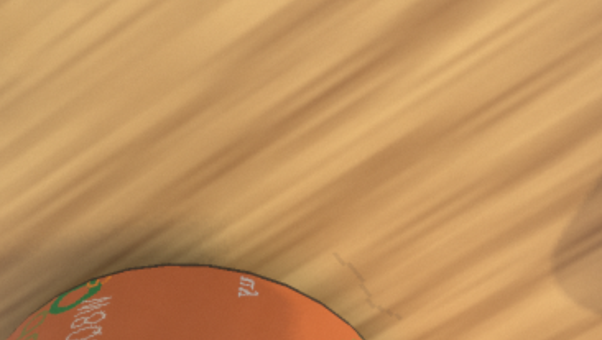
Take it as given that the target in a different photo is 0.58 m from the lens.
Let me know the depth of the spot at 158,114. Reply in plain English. That's 0.159 m.
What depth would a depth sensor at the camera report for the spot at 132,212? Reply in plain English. Close to 0.167 m.
